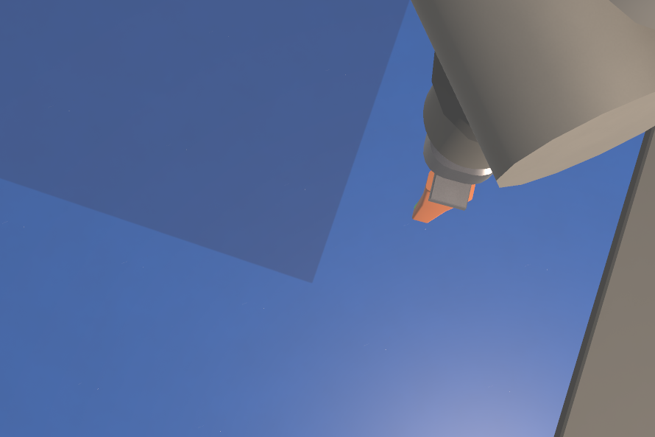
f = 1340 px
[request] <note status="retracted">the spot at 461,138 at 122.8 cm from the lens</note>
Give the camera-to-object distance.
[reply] 70.3 cm.
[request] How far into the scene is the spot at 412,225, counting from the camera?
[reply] 161.1 cm.
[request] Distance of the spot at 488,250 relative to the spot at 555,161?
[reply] 99.7 cm.
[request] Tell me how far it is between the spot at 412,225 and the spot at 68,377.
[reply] 44.7 cm.
